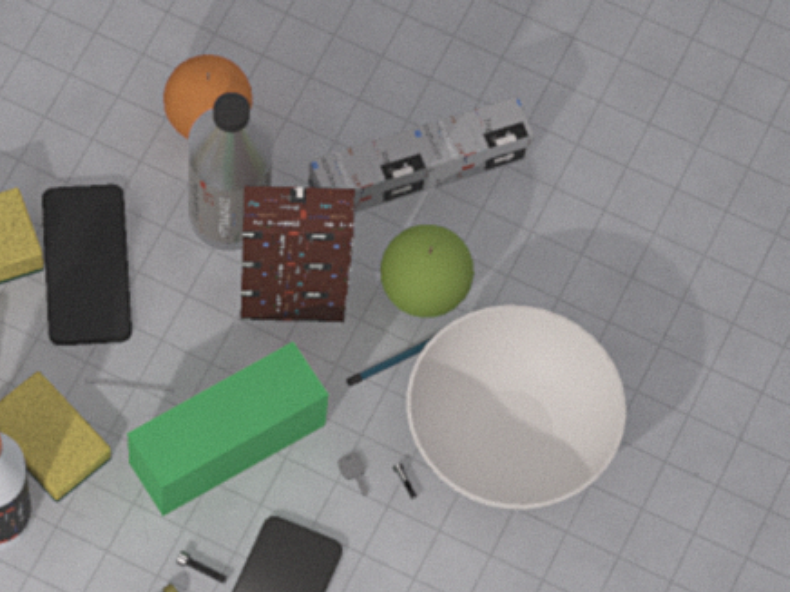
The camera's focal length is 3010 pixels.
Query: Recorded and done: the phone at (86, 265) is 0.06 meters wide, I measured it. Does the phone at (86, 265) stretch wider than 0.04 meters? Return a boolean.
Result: true
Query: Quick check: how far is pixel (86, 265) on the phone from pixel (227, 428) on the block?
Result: roughly 0.19 meters
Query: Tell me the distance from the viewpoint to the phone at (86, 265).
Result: roughly 2.22 meters
